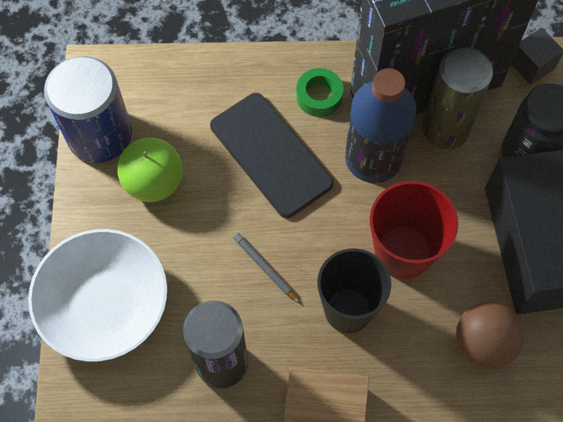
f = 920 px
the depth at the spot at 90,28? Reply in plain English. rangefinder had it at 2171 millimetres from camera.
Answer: 2171 millimetres, as you mentioned.
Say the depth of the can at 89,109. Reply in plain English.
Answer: The camera is 925 millimetres from the can at 89,109.
